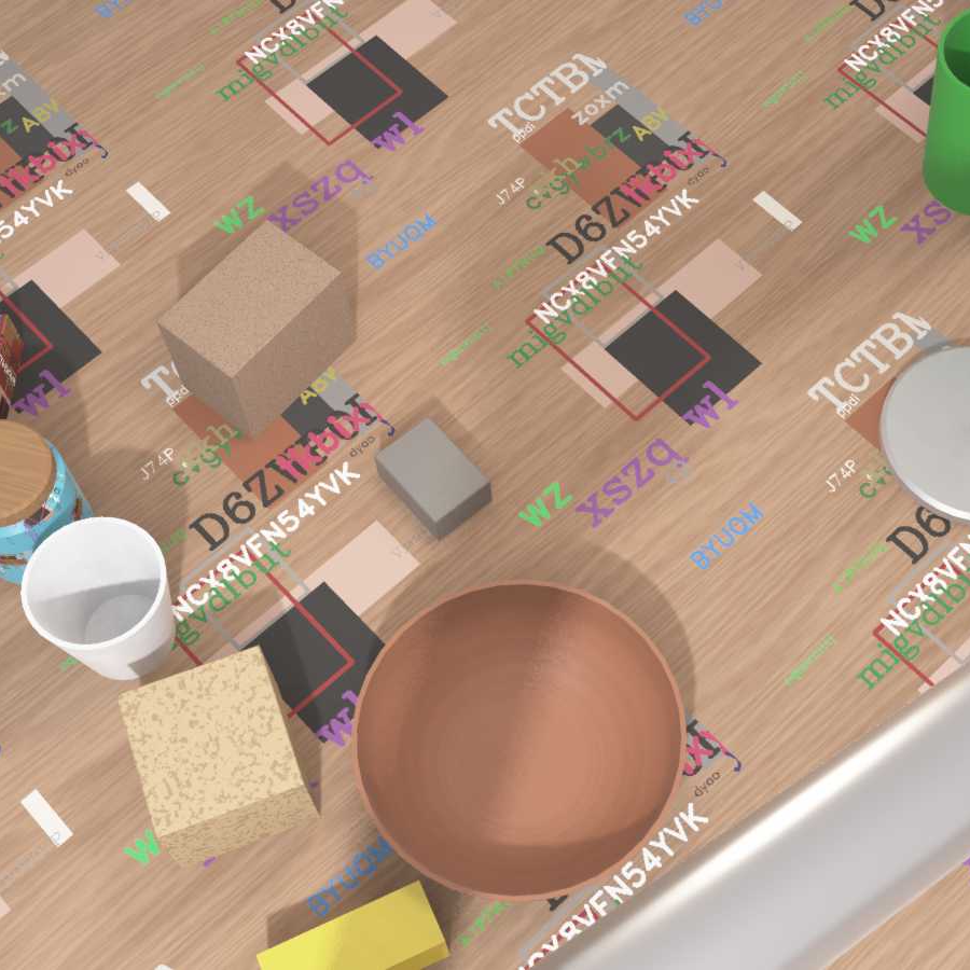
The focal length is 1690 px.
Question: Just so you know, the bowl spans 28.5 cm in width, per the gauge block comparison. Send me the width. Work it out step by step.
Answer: Actual size ≈ 28.5 cm (from the question)
Answer: 28.5 cm
